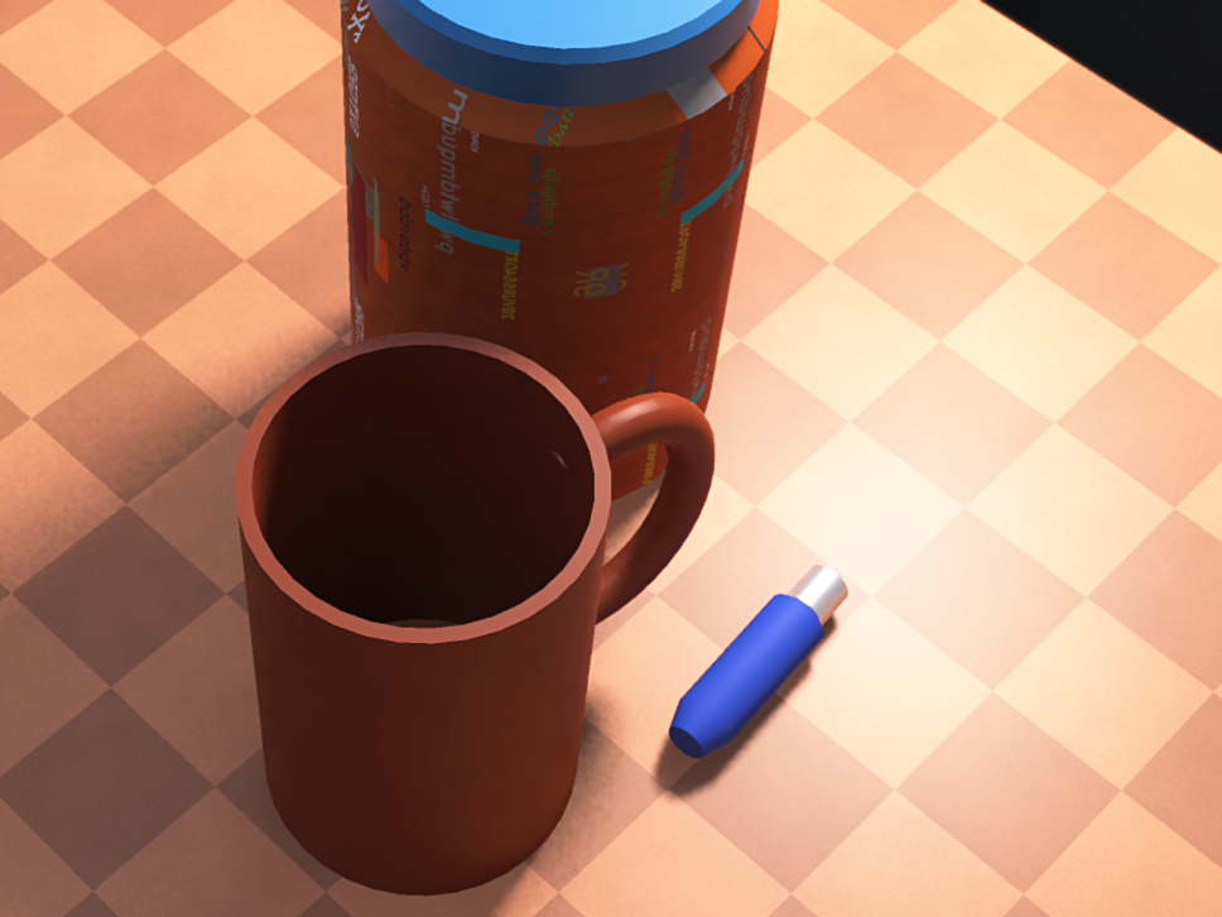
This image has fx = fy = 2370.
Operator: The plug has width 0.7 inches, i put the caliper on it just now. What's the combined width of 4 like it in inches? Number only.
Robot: 2.8
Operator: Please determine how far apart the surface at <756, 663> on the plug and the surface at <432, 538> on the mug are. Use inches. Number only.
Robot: 3.8
